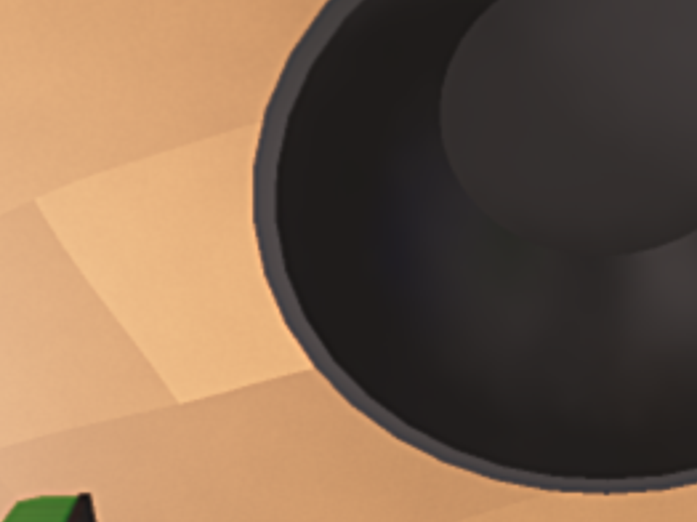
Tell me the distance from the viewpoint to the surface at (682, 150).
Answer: Looks like 0.212 m.
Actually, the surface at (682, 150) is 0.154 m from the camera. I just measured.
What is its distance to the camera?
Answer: Using the given value, 0.154 m.
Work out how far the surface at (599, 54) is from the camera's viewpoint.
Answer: The camera is 0.148 m from the surface at (599, 54).
